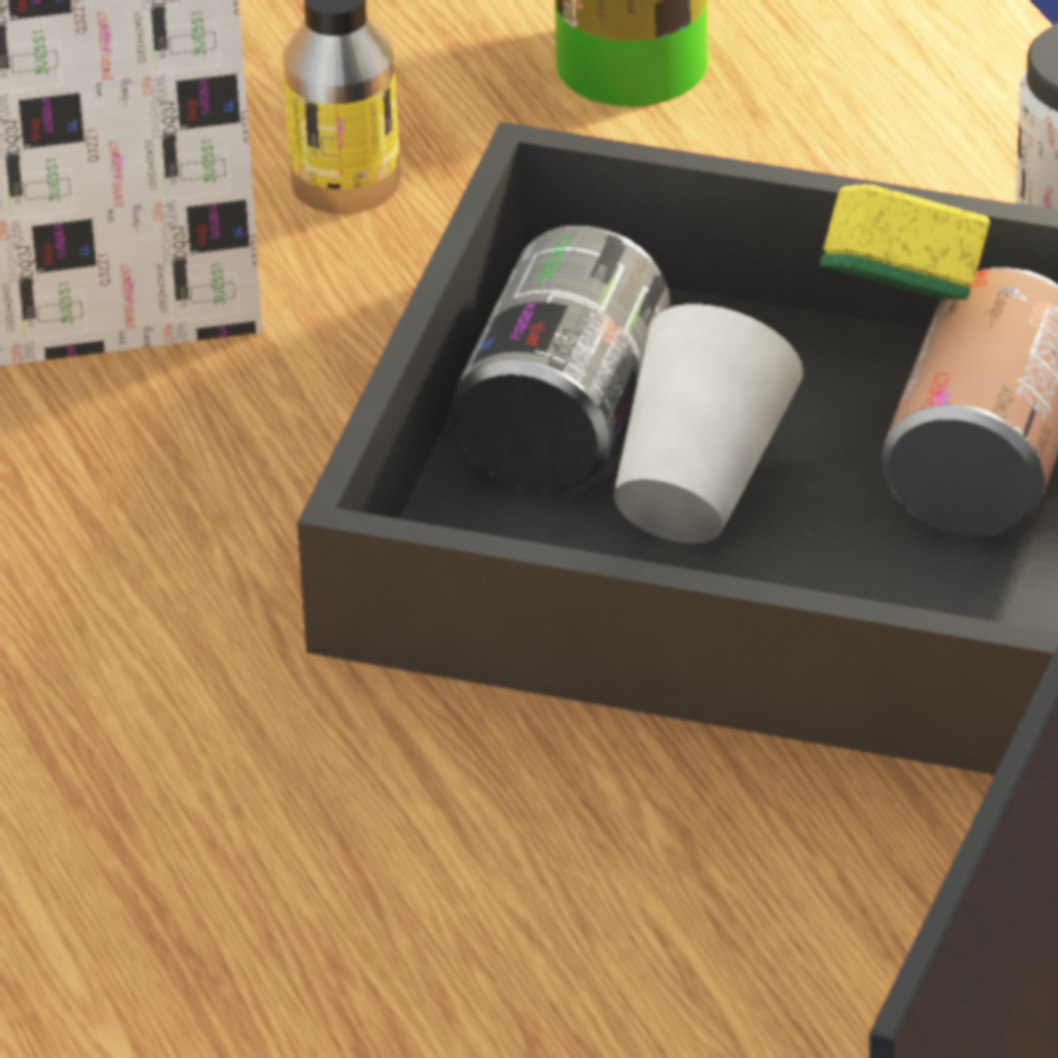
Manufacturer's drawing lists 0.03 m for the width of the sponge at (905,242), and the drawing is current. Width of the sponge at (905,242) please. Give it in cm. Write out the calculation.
Physical size: about 3.0 cm (as stated)
No estimate is needed, so the answer is 3.0 cm.
